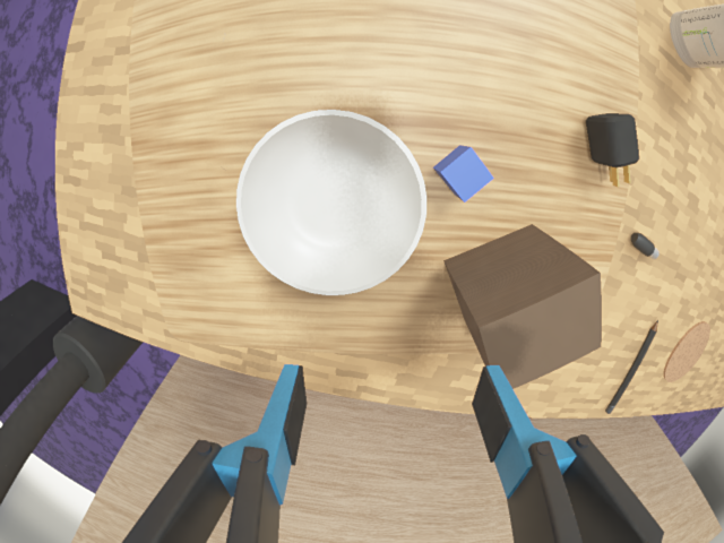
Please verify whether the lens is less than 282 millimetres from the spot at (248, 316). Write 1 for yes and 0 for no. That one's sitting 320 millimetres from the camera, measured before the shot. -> 0
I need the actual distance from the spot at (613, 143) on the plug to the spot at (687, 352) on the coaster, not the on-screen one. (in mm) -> I get 455 millimetres.
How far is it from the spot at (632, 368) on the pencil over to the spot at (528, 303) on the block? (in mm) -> Straight line: 358 millimetres.
